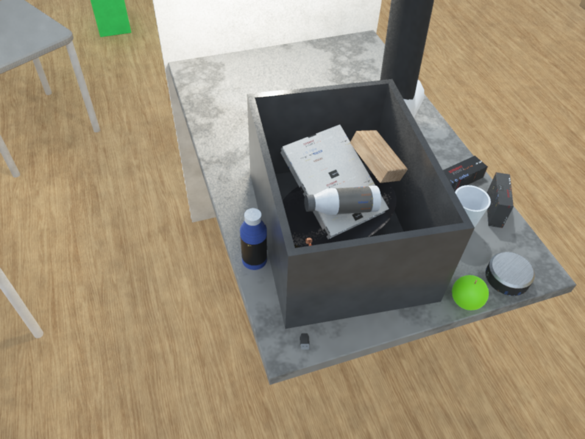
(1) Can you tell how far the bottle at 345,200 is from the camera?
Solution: 94.7 cm.
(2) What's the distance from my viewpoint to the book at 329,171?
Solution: 101.5 cm.
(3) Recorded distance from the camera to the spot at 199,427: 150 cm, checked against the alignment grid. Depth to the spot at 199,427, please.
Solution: 150 cm.
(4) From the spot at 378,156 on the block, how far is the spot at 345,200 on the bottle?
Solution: 11.4 cm.
